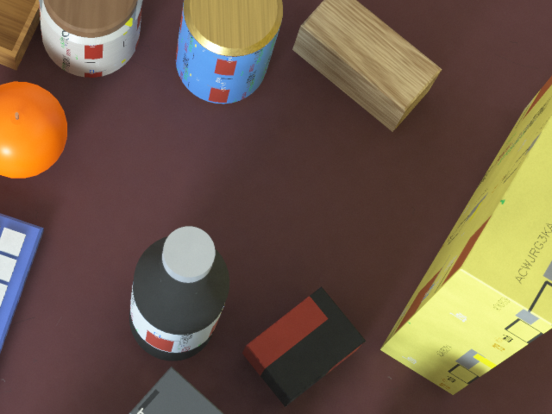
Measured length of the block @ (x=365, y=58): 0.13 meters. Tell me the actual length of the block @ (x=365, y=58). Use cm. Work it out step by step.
True size = 13.0 cm (your figure)
There's nothing to calculate: the length is 13.0 cm.
